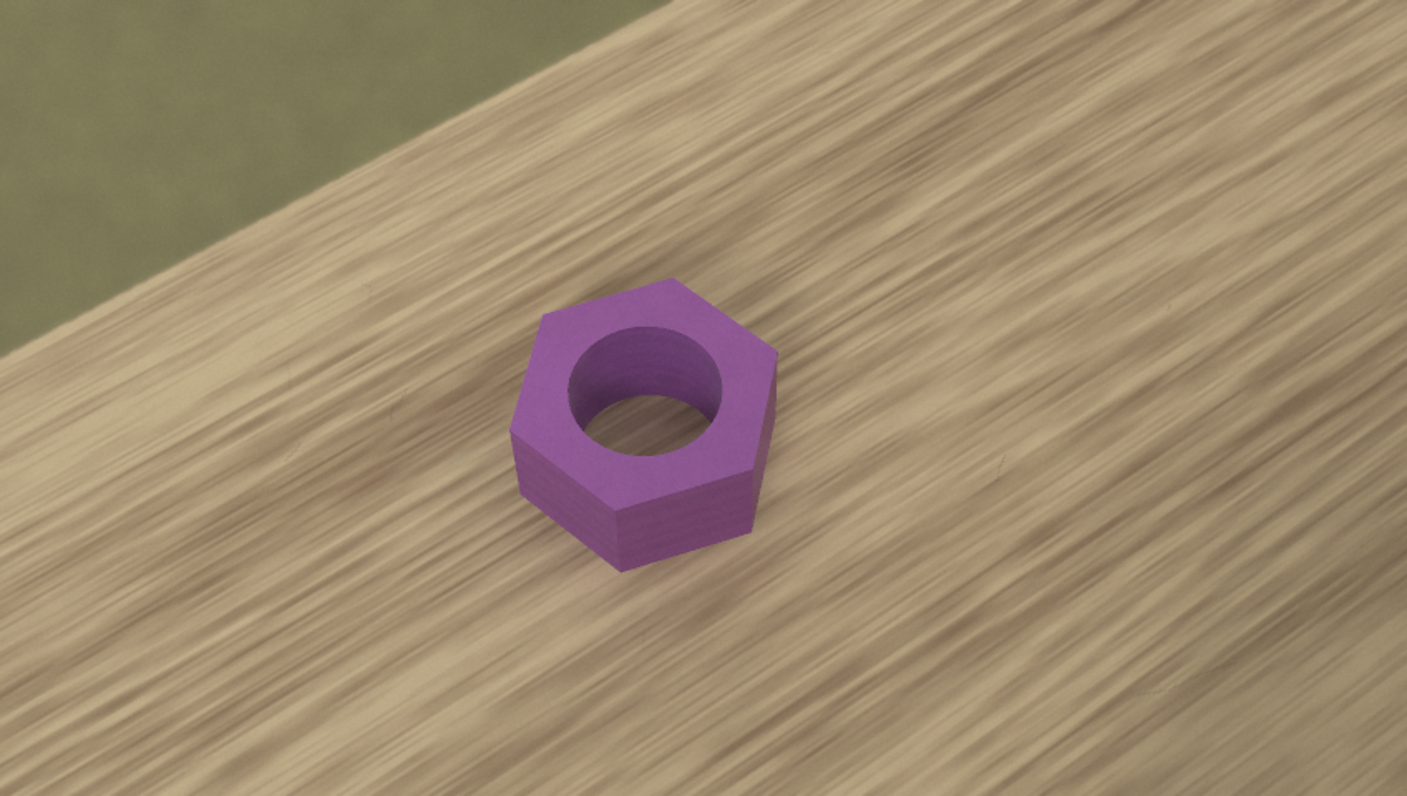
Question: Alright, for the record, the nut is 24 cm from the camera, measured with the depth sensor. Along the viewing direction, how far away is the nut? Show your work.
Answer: Depth = 24.0 cm (as stated)
So the depth is 24.0 cm.
